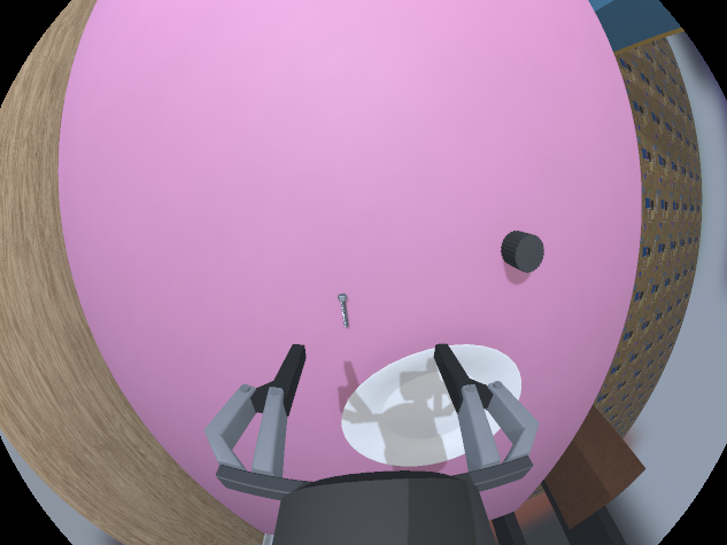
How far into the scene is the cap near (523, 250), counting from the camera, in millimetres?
199 mm
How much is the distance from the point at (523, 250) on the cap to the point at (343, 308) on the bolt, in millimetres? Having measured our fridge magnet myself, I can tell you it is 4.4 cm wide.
181 mm
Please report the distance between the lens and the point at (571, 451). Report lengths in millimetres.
656 mm
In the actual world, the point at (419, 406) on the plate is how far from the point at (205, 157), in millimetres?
379 mm
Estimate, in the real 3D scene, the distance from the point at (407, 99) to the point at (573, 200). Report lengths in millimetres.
220 mm
